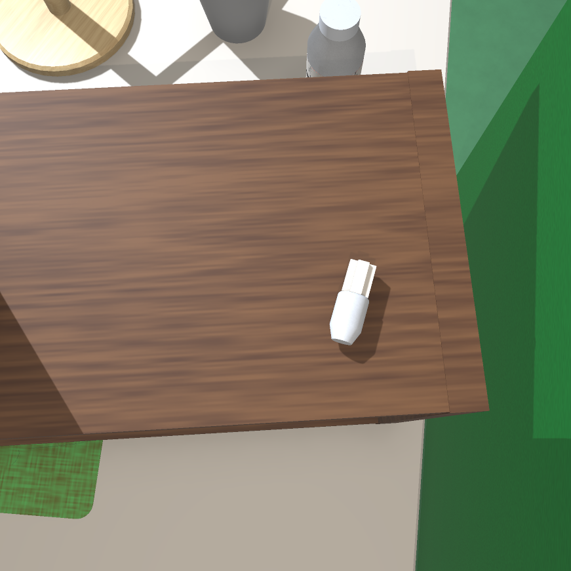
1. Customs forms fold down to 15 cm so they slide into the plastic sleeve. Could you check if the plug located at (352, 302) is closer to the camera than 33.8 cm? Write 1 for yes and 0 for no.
1
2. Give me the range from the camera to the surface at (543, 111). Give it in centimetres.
77.9 cm
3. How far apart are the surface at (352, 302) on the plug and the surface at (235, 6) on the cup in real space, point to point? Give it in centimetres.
35.6 cm
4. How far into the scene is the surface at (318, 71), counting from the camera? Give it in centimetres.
46.3 cm
